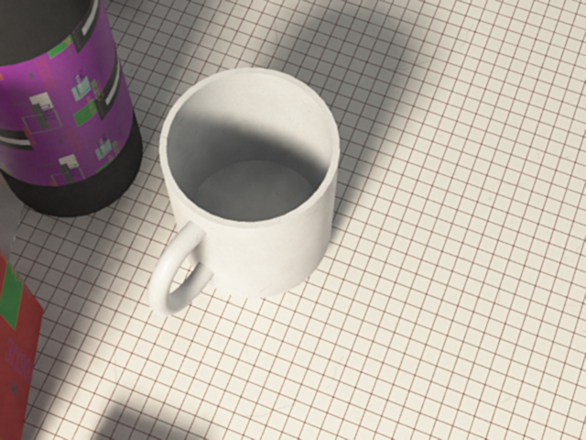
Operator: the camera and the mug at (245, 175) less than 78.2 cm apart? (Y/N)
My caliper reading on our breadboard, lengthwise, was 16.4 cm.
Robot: Y.
